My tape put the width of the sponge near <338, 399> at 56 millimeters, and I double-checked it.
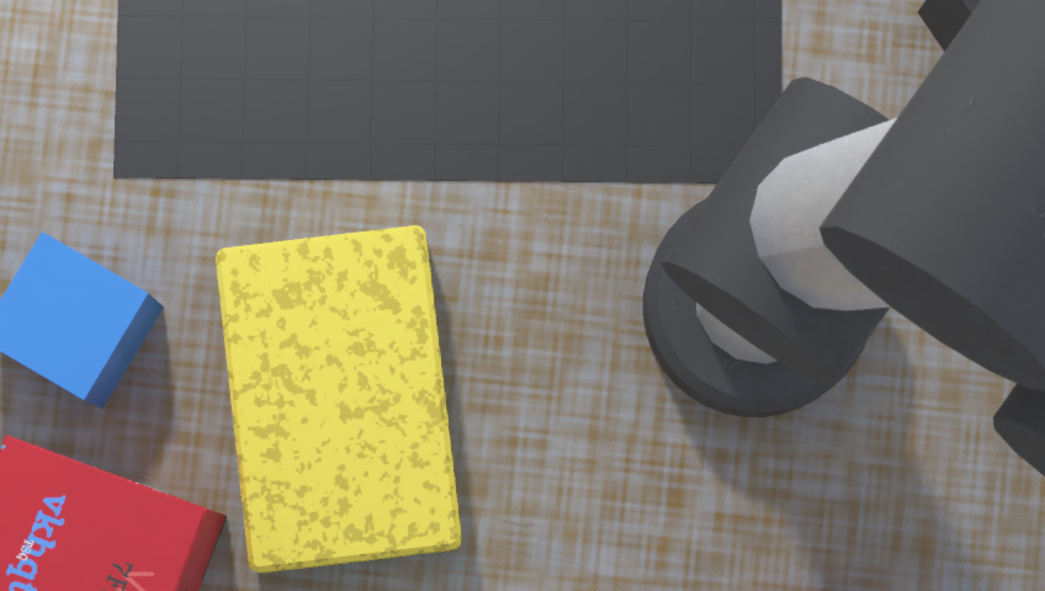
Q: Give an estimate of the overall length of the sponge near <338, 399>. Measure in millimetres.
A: about 86 millimeters
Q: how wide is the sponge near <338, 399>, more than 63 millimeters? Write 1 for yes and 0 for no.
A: 0
